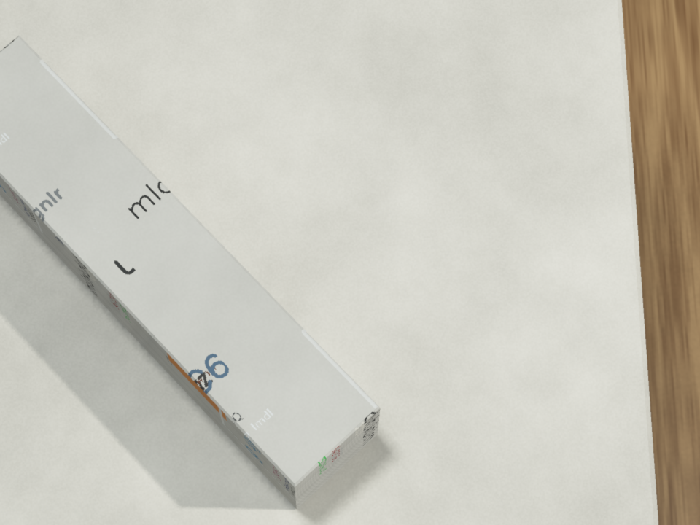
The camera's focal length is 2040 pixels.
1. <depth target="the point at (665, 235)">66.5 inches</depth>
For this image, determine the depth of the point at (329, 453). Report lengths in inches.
26.7 inches.
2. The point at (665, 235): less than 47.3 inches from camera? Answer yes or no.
No.
